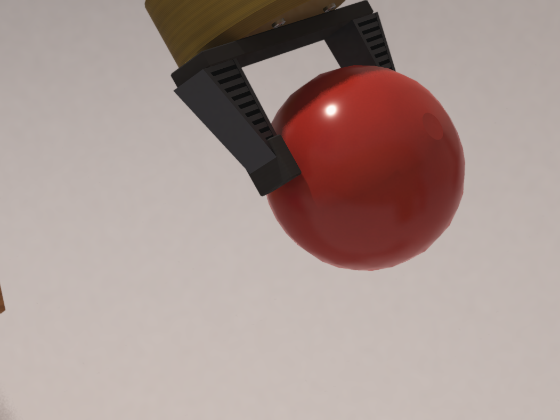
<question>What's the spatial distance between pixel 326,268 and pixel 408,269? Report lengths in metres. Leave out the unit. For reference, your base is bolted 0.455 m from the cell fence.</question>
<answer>0.119</answer>
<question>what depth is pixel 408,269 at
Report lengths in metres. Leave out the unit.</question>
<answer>2.072</answer>
